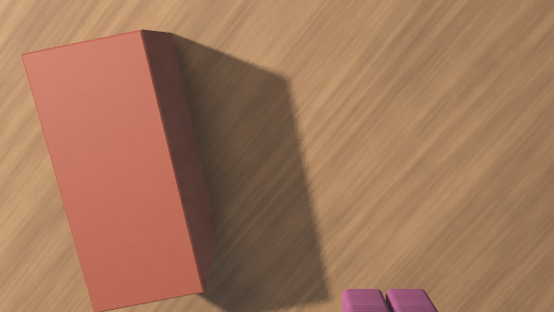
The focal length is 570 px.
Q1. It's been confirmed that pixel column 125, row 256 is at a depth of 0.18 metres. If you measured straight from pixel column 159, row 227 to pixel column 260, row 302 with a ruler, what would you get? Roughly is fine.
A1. It comes to 0.08 metres.

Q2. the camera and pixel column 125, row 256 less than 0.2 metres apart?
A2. yes

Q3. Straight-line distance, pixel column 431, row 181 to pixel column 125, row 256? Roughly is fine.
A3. 0.12 metres

